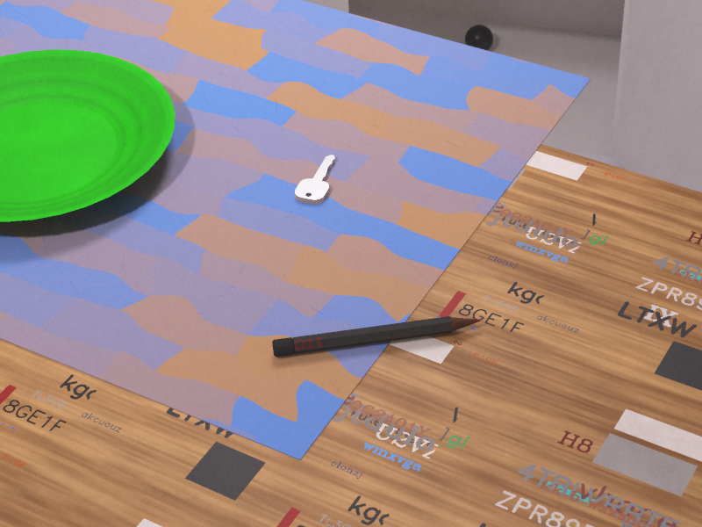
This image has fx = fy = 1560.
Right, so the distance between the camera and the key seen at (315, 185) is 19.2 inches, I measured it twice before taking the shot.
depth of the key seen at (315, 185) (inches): 19.2
